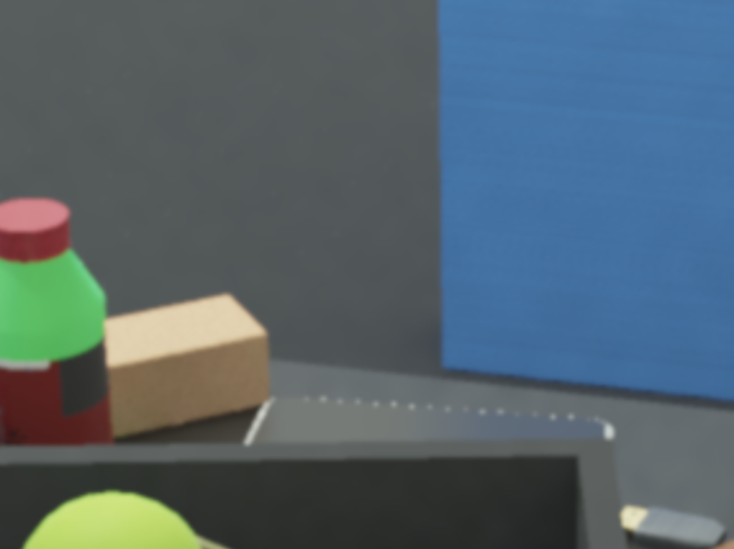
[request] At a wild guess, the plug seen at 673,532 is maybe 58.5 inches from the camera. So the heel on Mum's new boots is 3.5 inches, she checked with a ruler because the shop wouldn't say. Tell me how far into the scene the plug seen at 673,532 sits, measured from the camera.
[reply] 43.5 inches
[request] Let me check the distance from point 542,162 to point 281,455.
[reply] 59.1 inches
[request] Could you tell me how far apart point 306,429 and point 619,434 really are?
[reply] 5 inches
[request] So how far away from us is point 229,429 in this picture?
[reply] 47.5 inches
